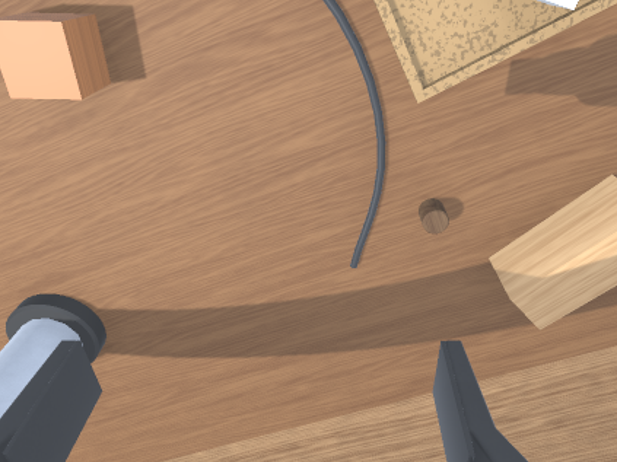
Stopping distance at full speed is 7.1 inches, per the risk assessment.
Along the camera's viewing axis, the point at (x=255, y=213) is 16.1 inches out.
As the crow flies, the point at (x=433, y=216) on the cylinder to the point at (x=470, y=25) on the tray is 5.7 inches.
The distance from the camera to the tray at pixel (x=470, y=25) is 12.6 inches.
